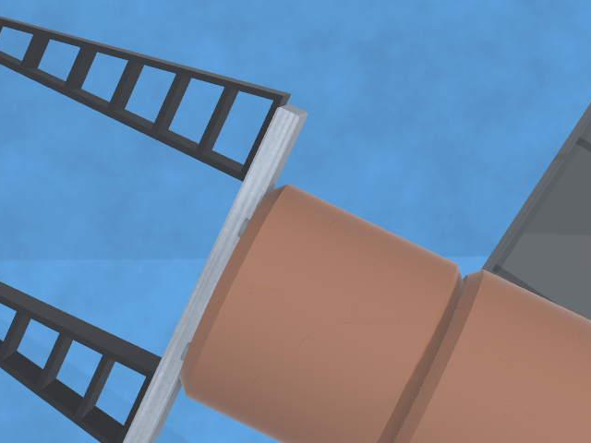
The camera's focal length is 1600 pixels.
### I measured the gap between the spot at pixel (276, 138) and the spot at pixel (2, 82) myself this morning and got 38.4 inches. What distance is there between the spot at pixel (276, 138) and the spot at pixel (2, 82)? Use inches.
38.4 inches

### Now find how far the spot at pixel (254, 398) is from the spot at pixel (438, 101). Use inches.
38.2 inches

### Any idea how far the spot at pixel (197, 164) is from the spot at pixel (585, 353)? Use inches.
38 inches

